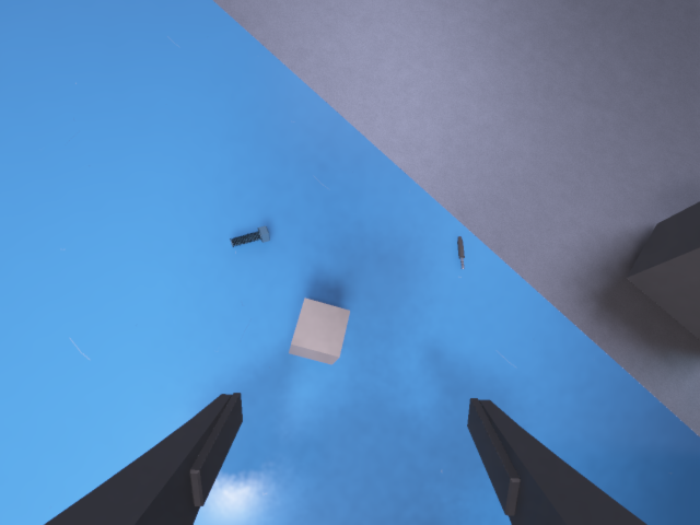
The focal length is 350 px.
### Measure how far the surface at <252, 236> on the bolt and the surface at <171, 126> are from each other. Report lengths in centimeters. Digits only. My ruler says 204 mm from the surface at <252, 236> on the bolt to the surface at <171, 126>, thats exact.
20.4

